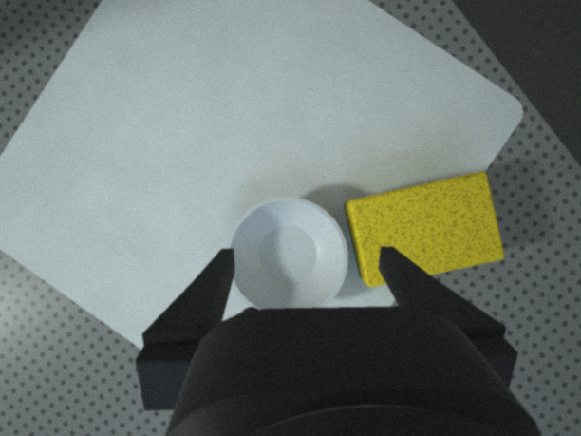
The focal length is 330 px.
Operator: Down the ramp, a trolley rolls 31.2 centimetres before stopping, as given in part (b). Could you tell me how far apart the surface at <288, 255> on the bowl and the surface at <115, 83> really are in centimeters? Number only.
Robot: 21.5
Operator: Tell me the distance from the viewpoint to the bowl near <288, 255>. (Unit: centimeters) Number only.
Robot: 28.6
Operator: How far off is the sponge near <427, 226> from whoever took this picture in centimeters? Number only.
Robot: 25
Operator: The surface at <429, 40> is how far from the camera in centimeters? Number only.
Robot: 28.6
